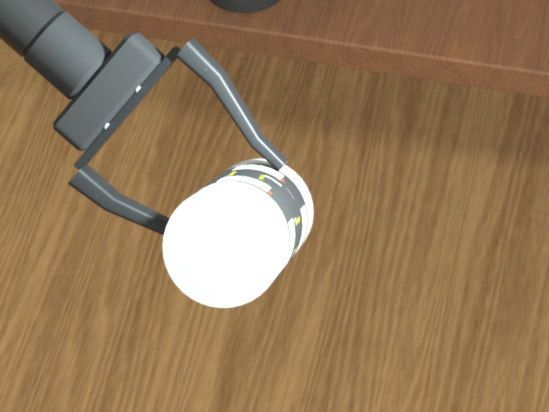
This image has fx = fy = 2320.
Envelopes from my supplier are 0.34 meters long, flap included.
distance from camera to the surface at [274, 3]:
2.09 meters
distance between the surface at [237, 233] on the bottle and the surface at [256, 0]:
0.65 meters
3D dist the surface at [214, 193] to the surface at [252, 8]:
0.64 meters
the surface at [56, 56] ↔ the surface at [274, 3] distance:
0.53 meters
